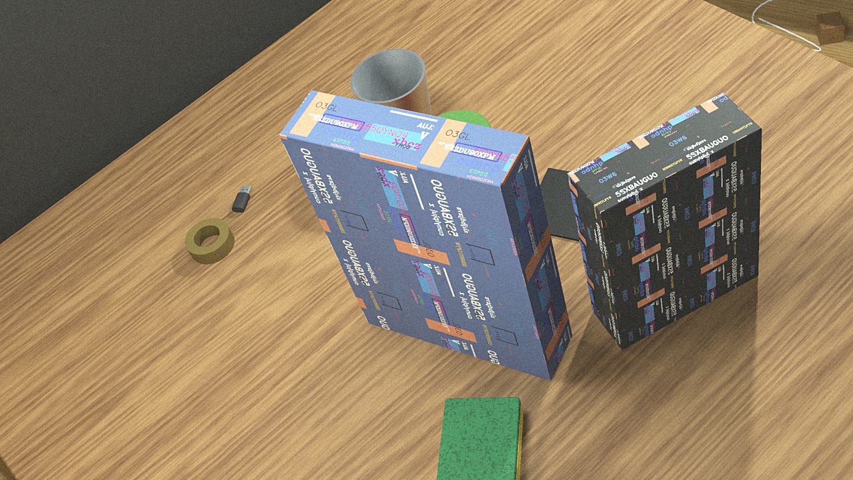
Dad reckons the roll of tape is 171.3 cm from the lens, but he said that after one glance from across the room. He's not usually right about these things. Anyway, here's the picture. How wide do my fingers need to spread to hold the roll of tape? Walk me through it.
Depth ≈ 124.4 cm
Endpoints: (190, 253), (229, 228)
Size in pixels = √((229 − 190)² + (253 − 228)²) = 46 px
Focal length ≈ 1070 px
Real size = depth × size in pixels / focal length = 124.4 × 46 / 1070 = 5.3 cm
